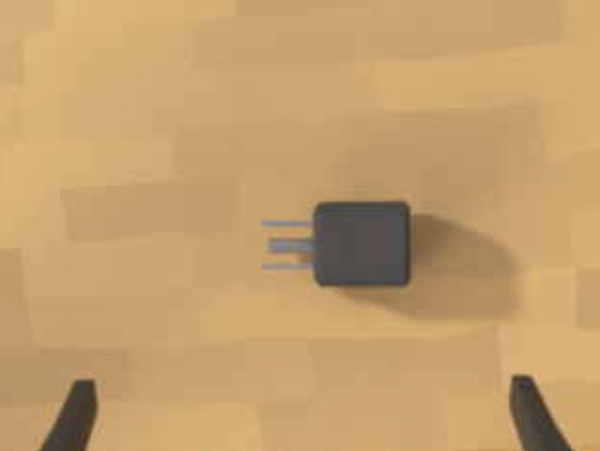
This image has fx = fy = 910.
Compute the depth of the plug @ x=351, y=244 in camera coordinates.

25.7 centimetres.

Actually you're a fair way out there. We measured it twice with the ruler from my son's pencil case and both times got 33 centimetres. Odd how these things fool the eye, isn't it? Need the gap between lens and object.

33 centimetres.

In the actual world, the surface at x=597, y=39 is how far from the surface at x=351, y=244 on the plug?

13.1 centimetres.

